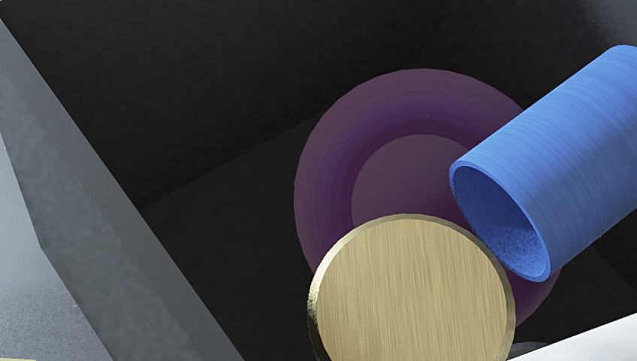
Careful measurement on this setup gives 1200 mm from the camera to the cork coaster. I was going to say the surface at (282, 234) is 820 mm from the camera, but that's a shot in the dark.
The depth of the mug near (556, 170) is 451 mm.
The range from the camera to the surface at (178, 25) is 534 mm.
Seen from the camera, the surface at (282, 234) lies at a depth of 641 mm.
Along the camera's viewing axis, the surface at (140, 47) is 529 mm out.
